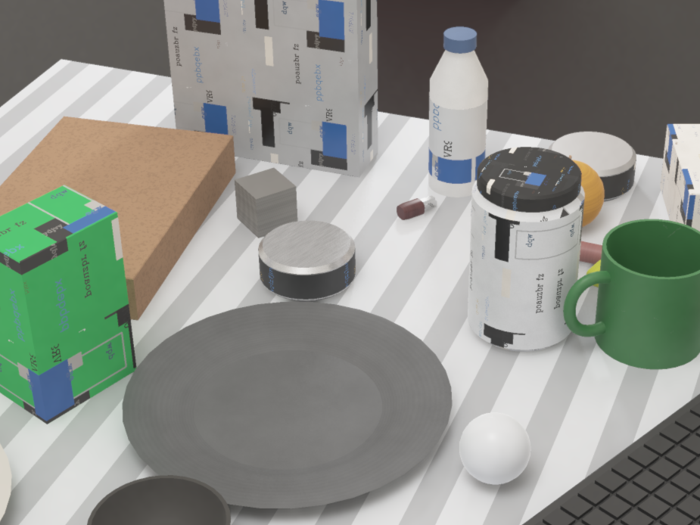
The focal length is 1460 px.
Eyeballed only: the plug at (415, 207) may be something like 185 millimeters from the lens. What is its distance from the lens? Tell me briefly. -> It's roughly 1370 millimeters from the lens.
